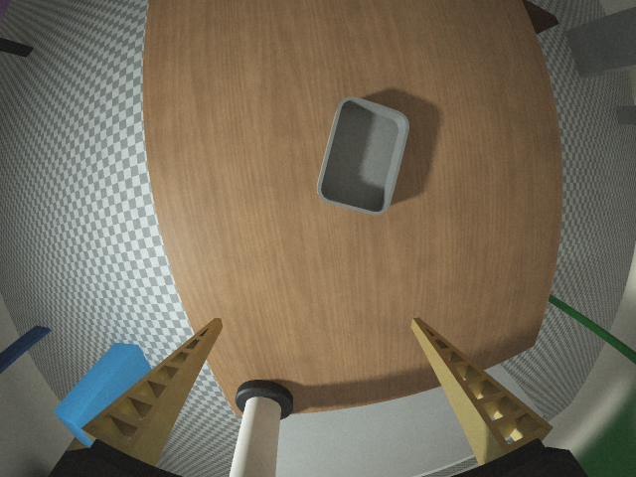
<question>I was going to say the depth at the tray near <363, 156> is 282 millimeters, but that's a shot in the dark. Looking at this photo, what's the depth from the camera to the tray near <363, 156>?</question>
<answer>Approx. 242 millimeters</answer>
